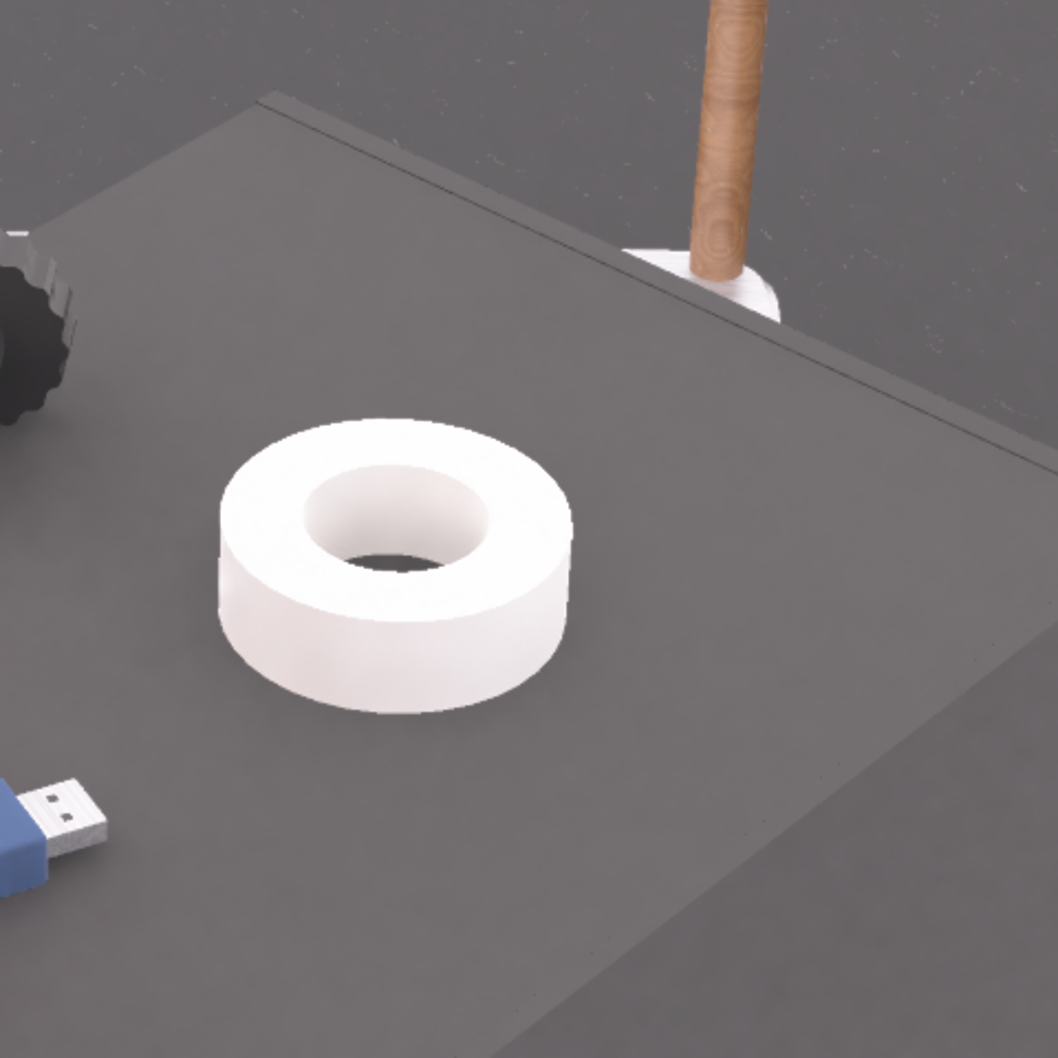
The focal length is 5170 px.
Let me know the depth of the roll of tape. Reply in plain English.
The camera sees the roll of tape at a depth of 85.3 centimeters.
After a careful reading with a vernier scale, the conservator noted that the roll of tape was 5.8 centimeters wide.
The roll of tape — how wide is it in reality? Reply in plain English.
The width of the roll of tape is 5.8 centimeters.
